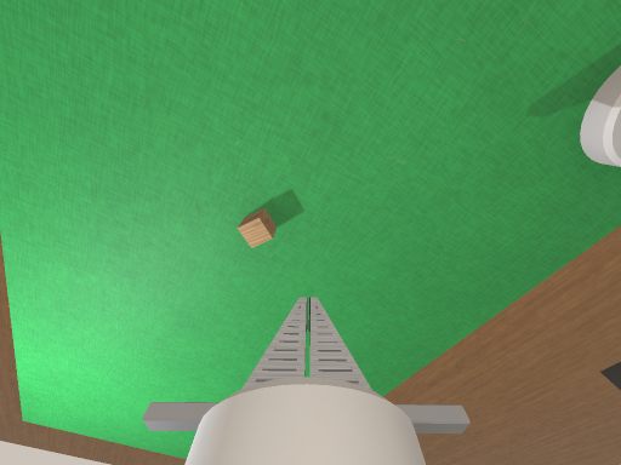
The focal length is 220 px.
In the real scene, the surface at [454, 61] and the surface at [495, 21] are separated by 1.2 in, point to point.
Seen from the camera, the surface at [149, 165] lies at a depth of 8.2 in.
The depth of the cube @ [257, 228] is 8.2 in.
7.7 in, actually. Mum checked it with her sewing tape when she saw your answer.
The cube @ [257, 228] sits 7.7 in from the camera.
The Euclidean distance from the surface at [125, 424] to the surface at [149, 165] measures 20.9 in.
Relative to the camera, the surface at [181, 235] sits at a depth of 9 in.
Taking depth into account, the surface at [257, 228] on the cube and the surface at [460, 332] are 11.2 in apart.
